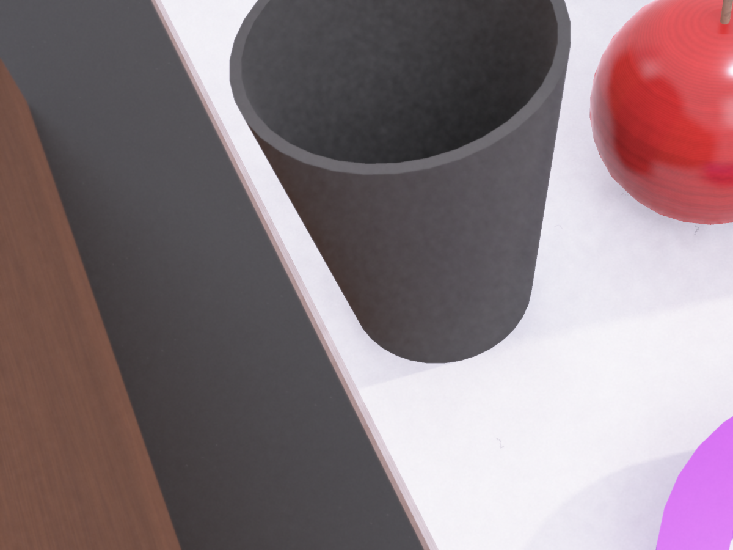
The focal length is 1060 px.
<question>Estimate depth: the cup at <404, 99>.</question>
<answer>31.1cm</answer>
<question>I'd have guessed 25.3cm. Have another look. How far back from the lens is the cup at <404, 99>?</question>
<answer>31.1cm</answer>
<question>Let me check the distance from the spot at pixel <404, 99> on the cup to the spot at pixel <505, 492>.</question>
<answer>11.6cm</answer>
